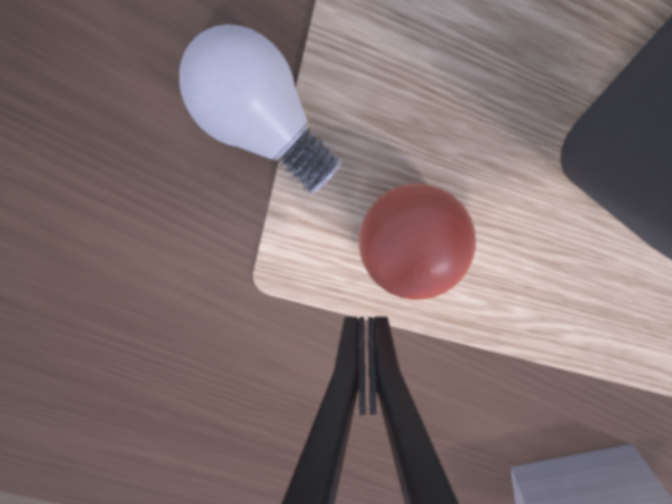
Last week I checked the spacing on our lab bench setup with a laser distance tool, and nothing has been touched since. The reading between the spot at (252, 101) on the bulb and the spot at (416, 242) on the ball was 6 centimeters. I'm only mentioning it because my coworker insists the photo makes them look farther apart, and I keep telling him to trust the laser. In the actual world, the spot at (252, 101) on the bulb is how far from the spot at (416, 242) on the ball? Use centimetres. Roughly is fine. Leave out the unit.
6
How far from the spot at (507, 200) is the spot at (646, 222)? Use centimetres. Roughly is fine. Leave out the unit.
5
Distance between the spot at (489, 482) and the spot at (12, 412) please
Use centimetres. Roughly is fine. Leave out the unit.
30
